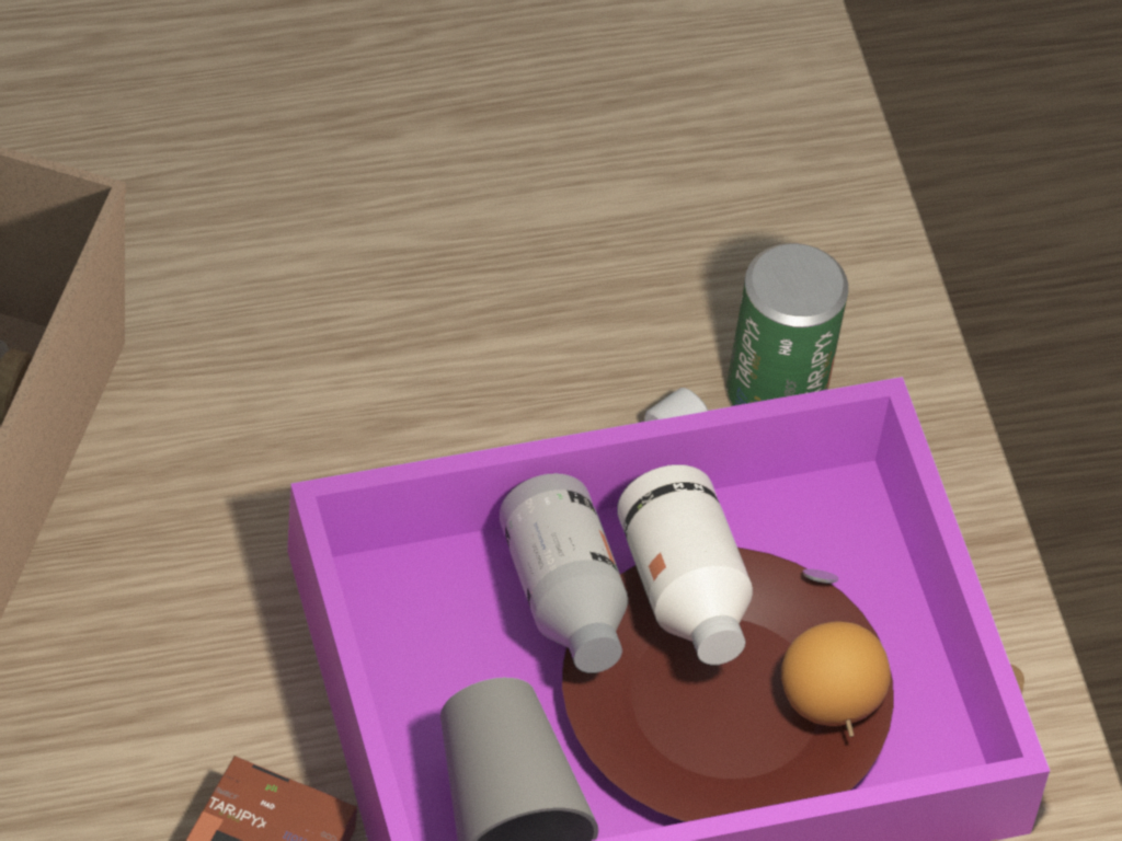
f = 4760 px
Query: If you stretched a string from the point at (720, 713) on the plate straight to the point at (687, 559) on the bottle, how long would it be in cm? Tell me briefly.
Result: Just about 11 centimeters.
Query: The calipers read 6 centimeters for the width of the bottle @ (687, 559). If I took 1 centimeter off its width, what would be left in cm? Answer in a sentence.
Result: That comes to 5 centimeters.
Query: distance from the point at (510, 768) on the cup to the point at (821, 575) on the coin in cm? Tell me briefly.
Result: Straight line: 26 centimeters.
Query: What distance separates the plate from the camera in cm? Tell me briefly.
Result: 285 centimeters.
